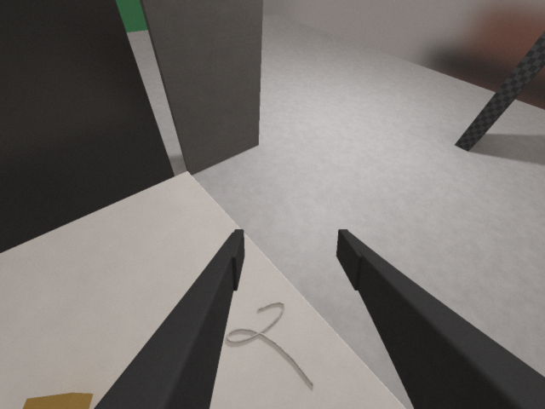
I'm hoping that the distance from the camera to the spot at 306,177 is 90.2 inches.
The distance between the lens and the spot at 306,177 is 68.5 inches.
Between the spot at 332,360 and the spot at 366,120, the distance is 95.1 inches.
